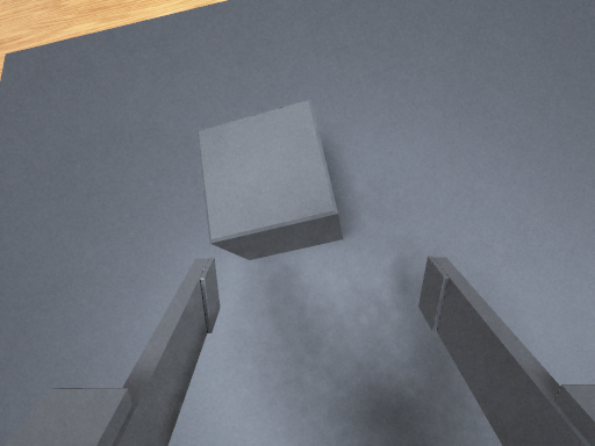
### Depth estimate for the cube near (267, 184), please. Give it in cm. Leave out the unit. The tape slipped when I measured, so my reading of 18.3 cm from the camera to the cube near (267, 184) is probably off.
14.5

